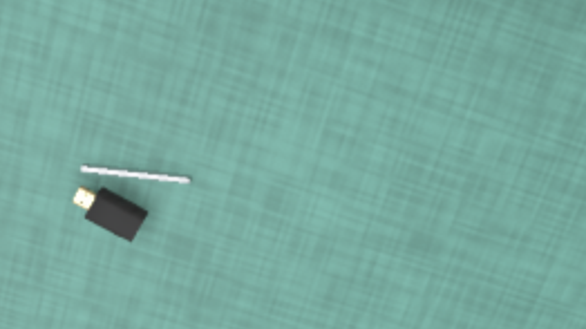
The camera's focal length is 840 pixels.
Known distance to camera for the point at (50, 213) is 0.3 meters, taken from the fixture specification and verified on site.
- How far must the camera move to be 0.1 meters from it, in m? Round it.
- 0.2 meters
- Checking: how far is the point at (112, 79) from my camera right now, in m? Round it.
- 0.28 meters
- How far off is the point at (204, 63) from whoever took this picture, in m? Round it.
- 0.28 meters
